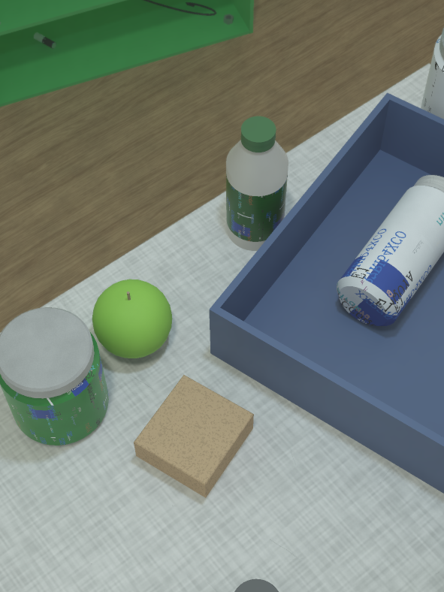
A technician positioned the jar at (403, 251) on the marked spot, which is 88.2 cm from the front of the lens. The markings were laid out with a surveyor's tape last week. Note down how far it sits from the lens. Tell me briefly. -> That's given as 88.2 cm.
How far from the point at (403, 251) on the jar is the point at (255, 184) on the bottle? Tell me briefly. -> It comes to 14.3 cm.
